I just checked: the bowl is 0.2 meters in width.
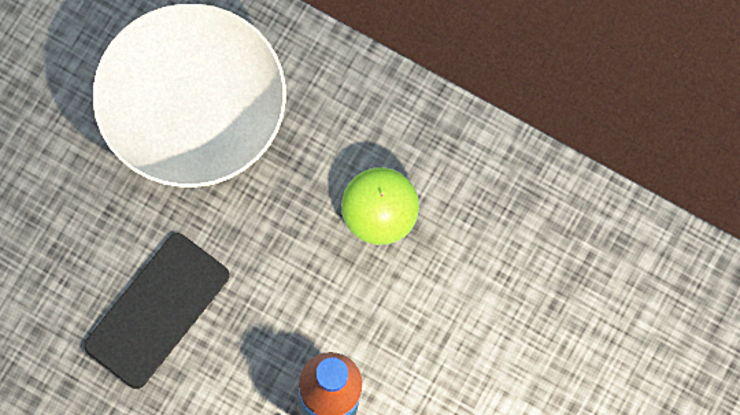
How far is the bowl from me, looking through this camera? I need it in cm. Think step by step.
Real size: about 20.0 cm (from the question)
Opposite edges: (93, 95), (284, 95)
Apparent size = 284 - 93 = 191 px
Focal length: about 2310 px
Depth = focal length * real size / apparent size = 2310 * 20.0 / 191 = 241.9 cm
